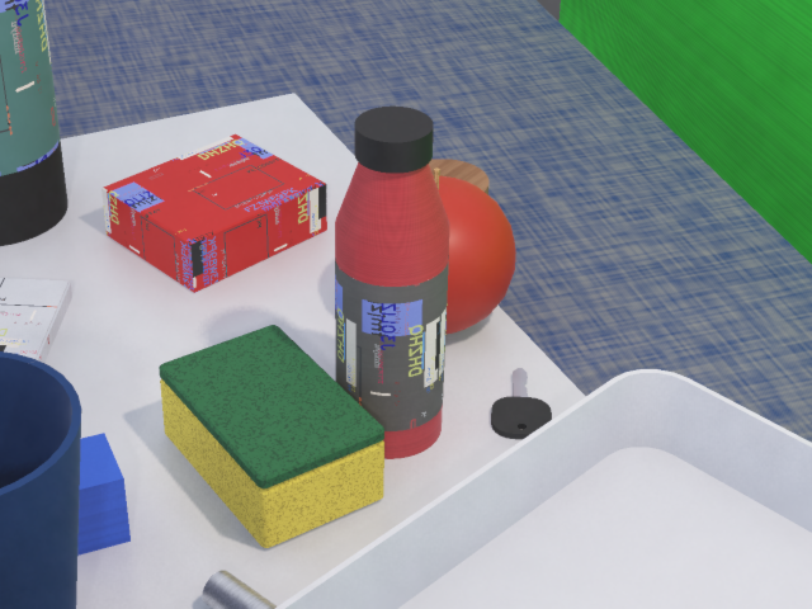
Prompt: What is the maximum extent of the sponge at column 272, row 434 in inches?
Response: close to 4 inches

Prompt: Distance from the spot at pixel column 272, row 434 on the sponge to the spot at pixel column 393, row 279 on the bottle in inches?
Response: Approximately 3 inches.

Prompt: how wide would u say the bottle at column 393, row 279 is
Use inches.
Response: Something like 2 inches.

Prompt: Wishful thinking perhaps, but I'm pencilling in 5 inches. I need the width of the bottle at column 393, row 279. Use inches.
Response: 2 inches or so.

